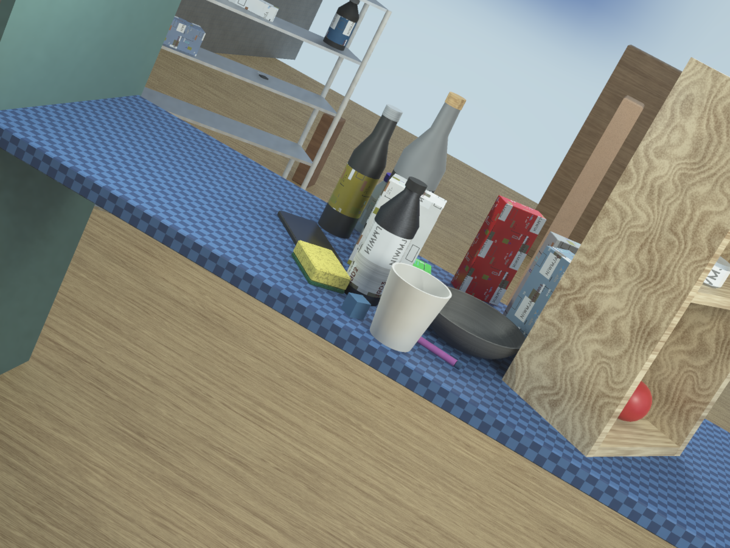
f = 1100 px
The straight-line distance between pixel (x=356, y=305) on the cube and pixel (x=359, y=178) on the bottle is 0.34m.
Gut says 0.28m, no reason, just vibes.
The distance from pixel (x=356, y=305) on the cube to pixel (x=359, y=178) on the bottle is 0.34m.
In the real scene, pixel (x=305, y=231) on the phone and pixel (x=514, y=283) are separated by 2.83m, point to point.
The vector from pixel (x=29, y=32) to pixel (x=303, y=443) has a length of 1.2m.
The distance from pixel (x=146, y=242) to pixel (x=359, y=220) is 1.31m.
